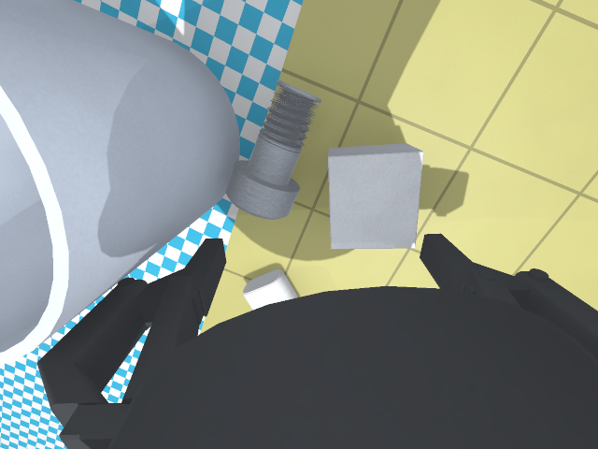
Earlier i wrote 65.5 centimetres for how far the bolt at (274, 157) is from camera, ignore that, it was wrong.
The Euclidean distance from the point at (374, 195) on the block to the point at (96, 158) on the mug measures 9 centimetres.
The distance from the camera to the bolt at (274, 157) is 11.5 centimetres.
